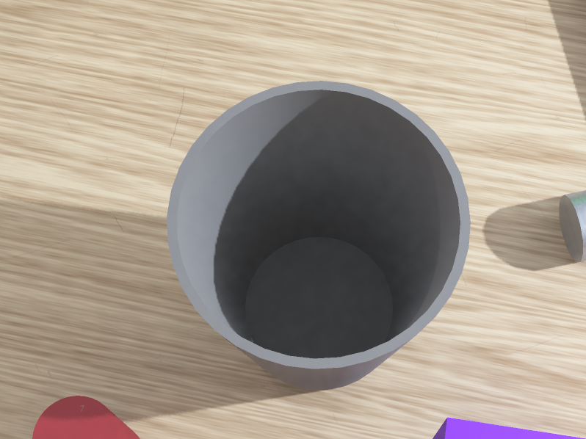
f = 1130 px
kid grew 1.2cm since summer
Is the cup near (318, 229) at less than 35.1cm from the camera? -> no
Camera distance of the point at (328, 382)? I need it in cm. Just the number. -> 38.6
